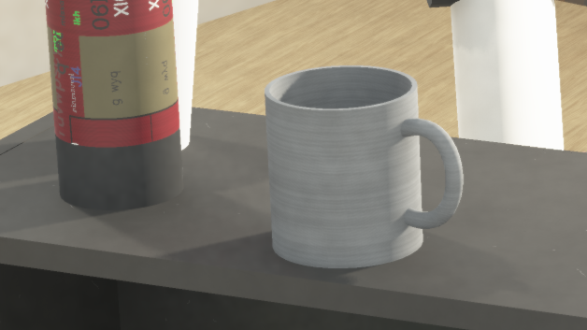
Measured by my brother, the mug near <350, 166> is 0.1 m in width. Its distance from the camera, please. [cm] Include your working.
Physical size = 10.0 cm (as stated)
Endpoints: (268, 170), (460, 160)
Size in the image = √((460 - 268)² + (170 - 160)²) = 192 px
Focal length ≈ 3400 px
Distance from the camera = focal length × physical size / size in the image = 3400 × 10.0 / 192 = 177.1 cm
